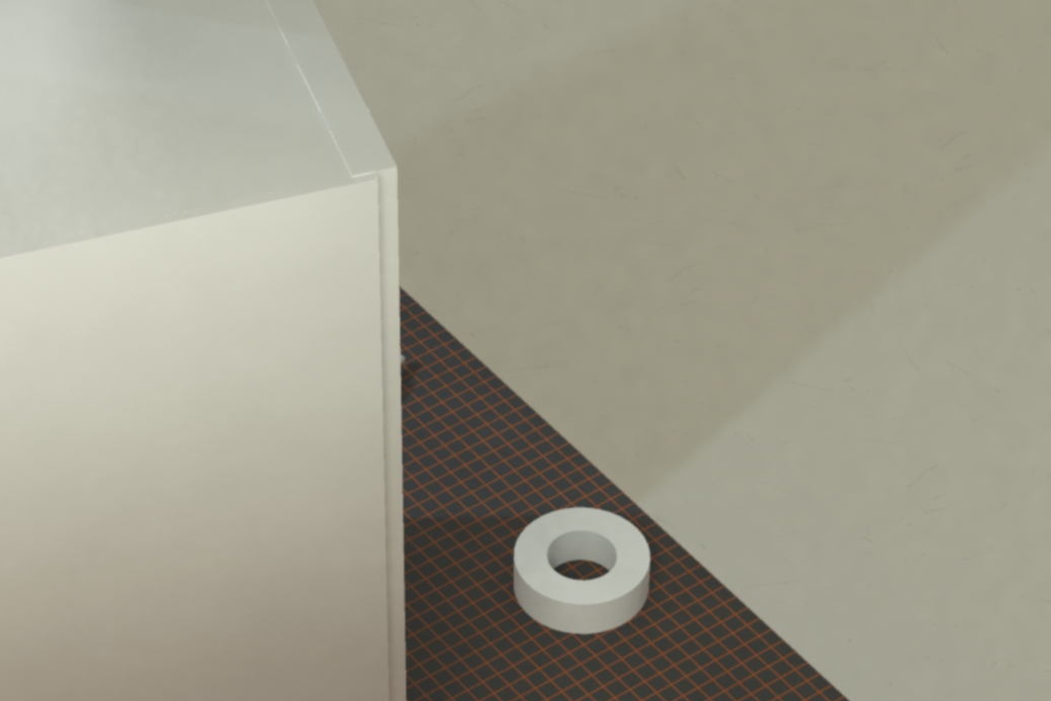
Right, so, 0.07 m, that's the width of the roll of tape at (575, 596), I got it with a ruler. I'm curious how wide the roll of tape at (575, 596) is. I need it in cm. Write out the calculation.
Actual size ≈ 7.0 cm (given)
There's nothing to calculate: the width is 7.0 cm.
